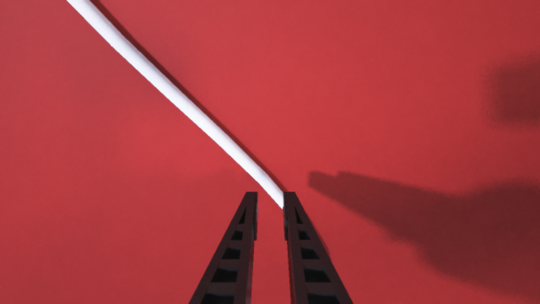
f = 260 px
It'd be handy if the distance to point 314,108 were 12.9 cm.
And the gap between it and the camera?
13 cm

